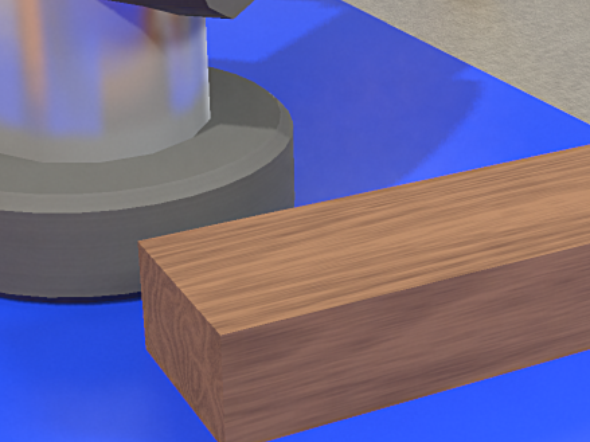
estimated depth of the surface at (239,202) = 42 centimeters
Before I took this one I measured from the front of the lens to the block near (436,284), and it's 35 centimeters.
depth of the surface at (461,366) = 36 centimeters
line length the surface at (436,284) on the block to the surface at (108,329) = 10 centimeters
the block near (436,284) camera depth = 35 centimeters
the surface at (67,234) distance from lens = 40 centimeters
